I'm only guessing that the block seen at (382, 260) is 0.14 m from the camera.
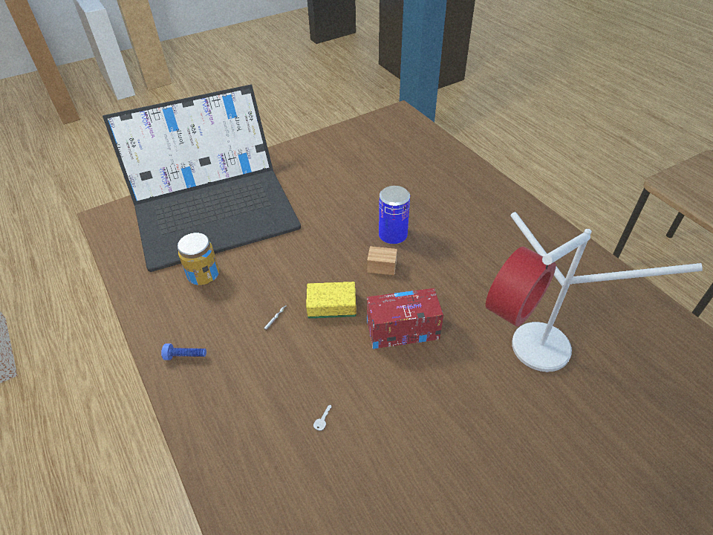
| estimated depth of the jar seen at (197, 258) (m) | 1.08 |
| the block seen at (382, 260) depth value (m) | 1.12 |
